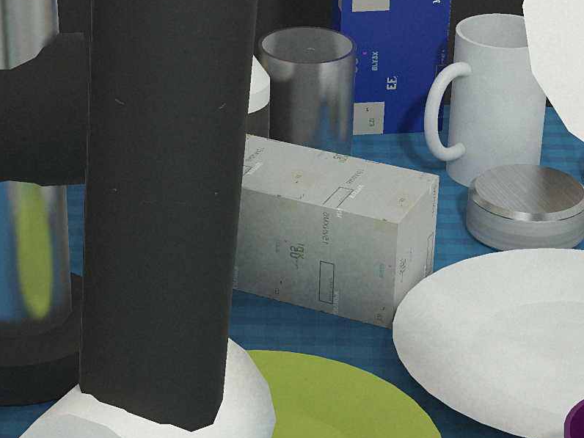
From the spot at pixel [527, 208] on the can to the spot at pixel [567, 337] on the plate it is 121mm.
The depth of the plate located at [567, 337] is 1071mm.
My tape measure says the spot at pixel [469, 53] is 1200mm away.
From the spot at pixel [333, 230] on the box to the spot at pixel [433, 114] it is 185mm.
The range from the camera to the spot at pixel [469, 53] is 1200mm.
